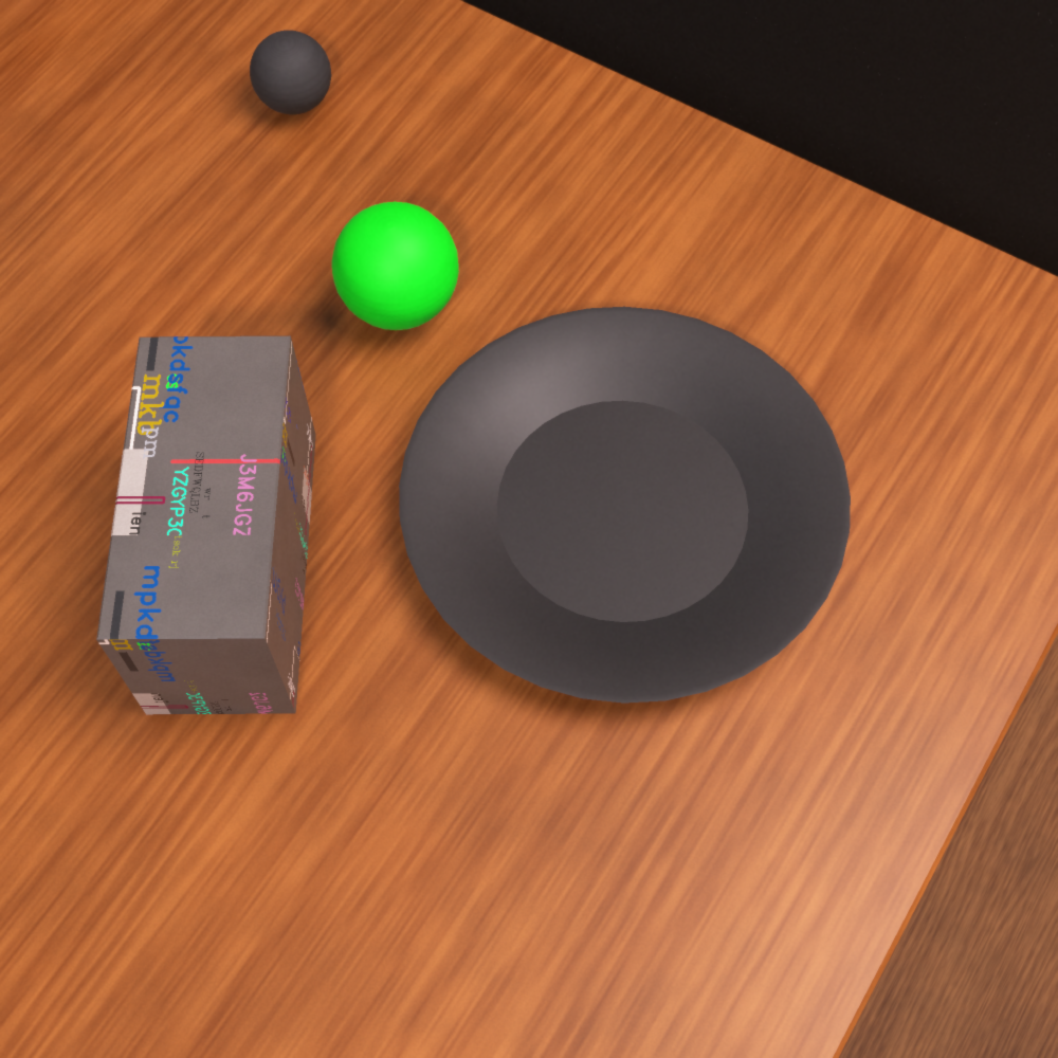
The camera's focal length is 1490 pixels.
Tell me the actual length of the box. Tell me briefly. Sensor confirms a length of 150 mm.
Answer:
I'll go with the given 150 mm.
